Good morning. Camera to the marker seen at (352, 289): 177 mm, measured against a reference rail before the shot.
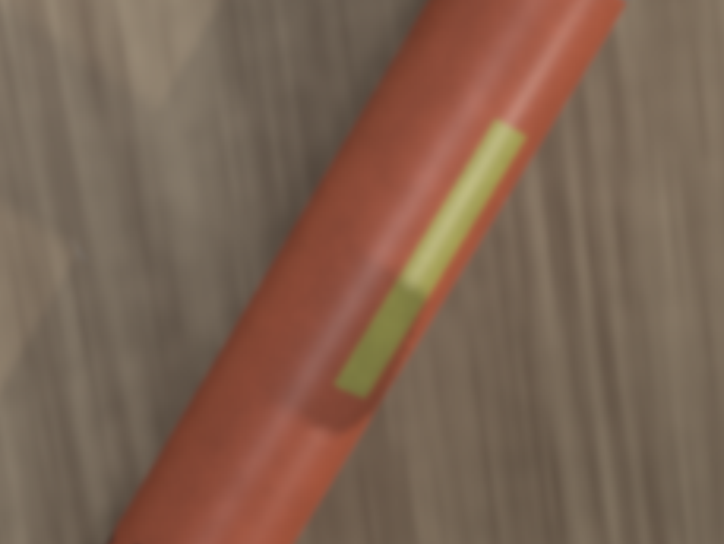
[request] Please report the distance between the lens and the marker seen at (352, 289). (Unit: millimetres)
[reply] 177 millimetres.
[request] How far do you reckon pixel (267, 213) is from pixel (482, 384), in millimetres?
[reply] 38 millimetres.
